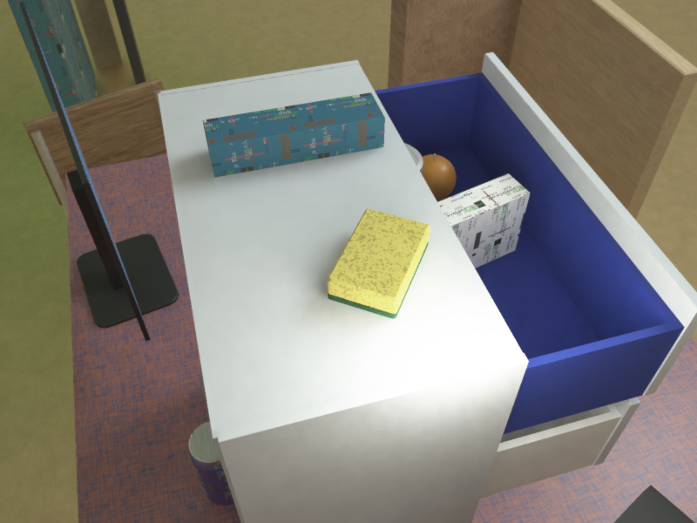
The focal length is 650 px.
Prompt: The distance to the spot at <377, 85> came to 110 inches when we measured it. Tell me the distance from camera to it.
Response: 110 inches

